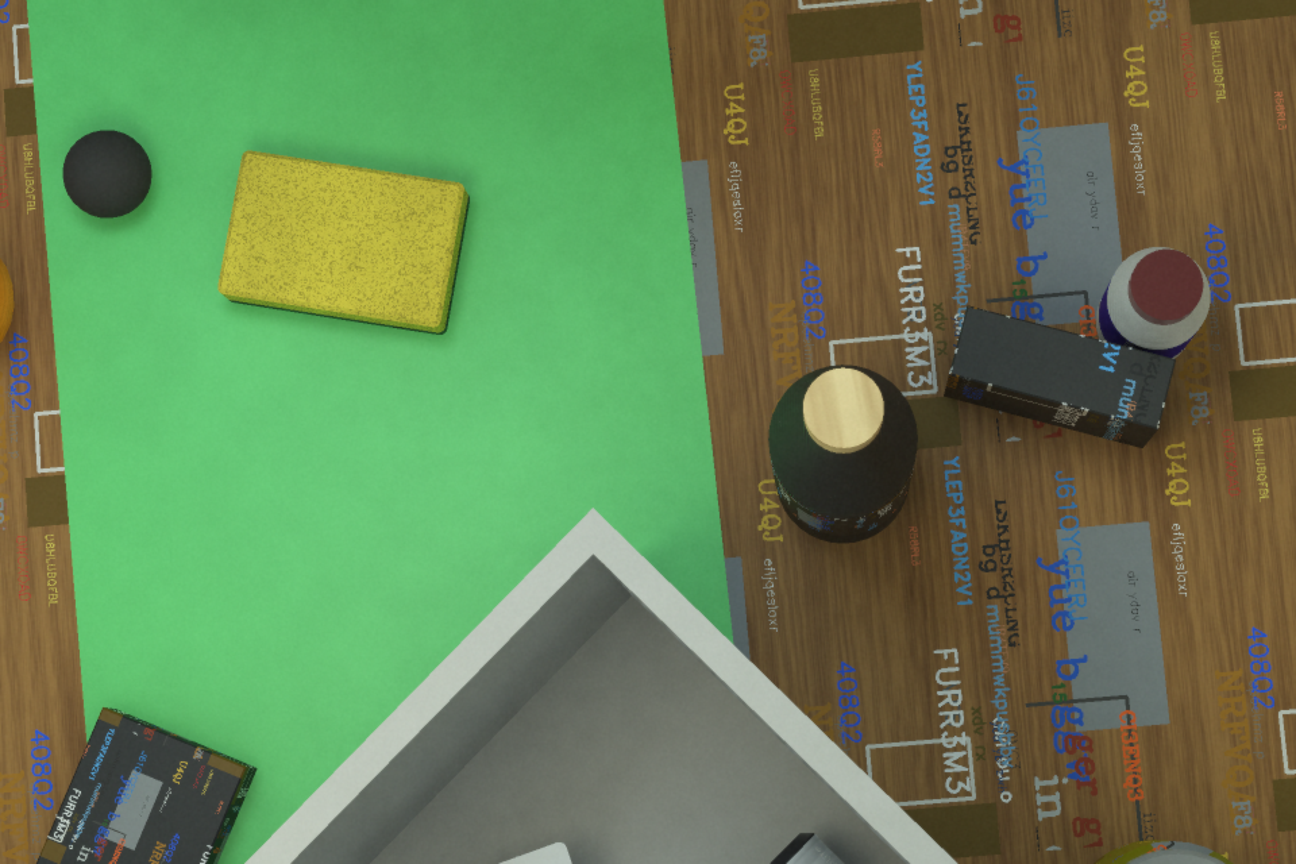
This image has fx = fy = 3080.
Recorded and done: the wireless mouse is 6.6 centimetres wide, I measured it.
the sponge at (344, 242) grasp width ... 6.9 centimetres
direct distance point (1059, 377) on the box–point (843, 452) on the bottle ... 18 centimetres
